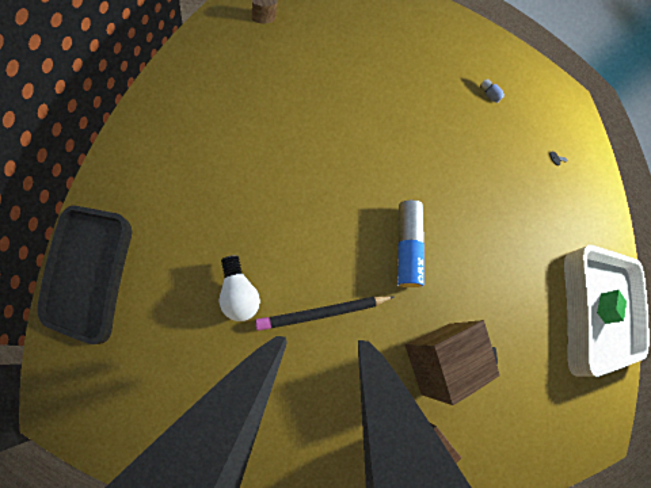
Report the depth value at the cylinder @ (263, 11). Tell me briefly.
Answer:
Somewhere near 28.4 cm.
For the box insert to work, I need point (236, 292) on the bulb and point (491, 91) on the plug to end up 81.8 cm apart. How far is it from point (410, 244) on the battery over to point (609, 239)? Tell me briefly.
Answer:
approx 40.2 cm
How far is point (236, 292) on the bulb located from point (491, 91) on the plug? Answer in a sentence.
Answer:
I'd say 39.1 cm.
